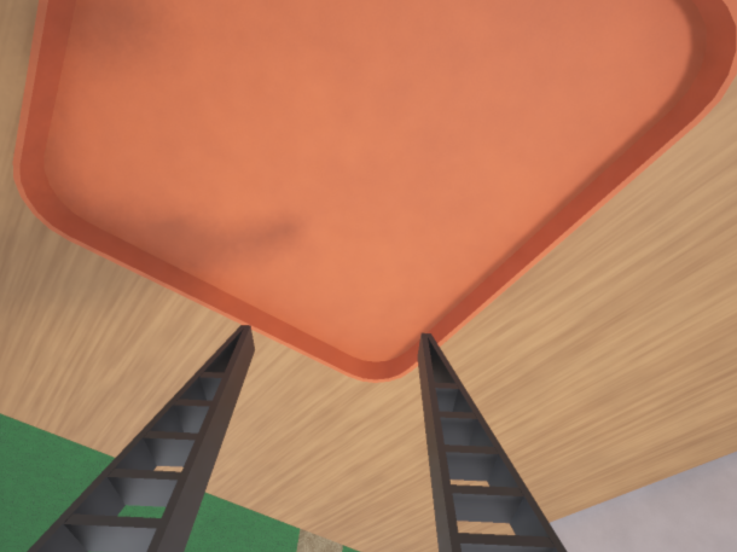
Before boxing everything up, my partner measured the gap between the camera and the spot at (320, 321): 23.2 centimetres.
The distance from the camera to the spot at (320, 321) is 23.2 centimetres.
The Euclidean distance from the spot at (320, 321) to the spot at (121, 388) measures 16.6 centimetres.
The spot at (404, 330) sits 23.4 centimetres from the camera.
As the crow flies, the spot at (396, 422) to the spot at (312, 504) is 15.3 centimetres.
